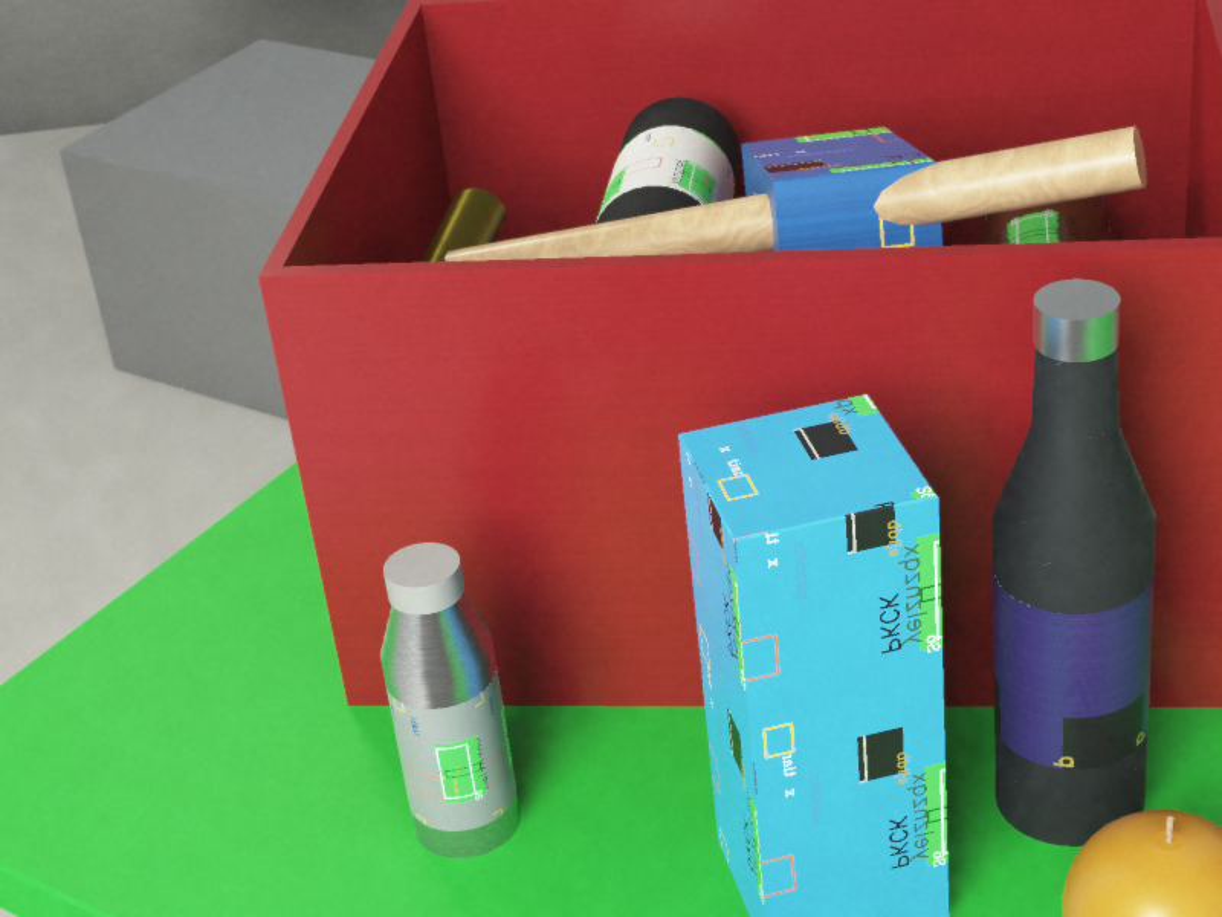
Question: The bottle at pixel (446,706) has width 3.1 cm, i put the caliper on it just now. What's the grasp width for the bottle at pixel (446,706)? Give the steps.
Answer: Real size ~ 3.1 cm (from the question)
No estimate is needed, so the answer is 3.1 cm.
